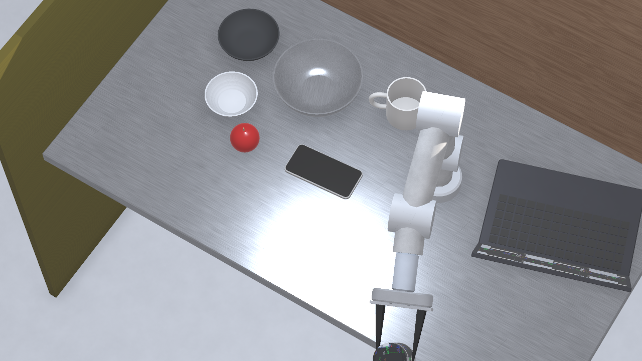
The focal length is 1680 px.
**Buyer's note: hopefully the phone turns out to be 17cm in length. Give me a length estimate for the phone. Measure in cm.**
Probably 15 cm.

